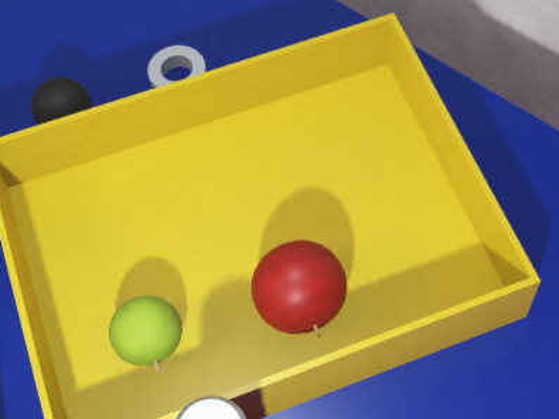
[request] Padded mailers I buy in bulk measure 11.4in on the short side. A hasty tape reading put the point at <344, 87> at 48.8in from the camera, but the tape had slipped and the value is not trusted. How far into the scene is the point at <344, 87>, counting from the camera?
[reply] 39.2in
